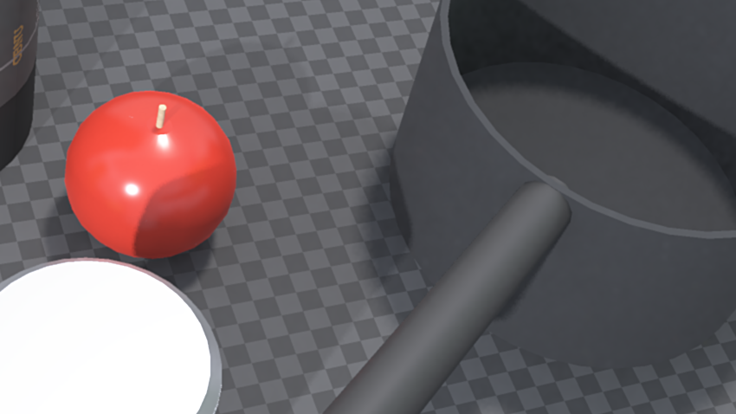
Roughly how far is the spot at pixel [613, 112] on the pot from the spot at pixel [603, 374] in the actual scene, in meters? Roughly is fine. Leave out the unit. 0.14
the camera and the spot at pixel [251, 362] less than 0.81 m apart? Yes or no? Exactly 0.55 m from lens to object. yes
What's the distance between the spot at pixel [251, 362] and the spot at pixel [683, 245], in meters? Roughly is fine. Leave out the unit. 0.17
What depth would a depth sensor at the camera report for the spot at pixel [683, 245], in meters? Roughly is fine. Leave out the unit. 0.51
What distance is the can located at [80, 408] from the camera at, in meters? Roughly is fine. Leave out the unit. 0.4
